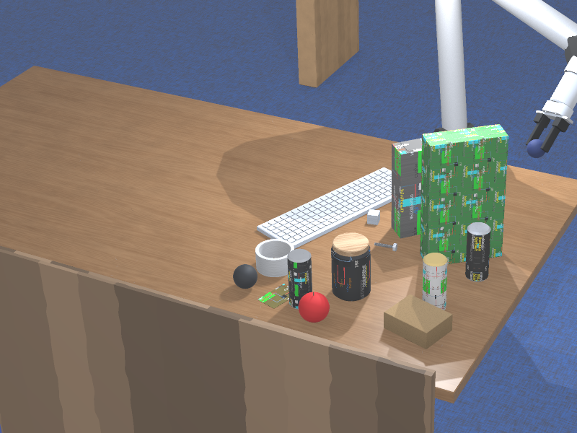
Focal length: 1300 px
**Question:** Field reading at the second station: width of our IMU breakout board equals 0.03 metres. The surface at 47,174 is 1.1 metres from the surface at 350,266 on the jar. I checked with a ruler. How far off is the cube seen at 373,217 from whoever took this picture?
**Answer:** 3.45 metres

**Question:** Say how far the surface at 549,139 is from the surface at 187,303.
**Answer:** 0.96 metres

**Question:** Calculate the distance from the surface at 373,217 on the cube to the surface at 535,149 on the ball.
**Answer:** 0.52 metres

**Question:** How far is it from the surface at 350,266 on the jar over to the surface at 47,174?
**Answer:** 1.1 metres

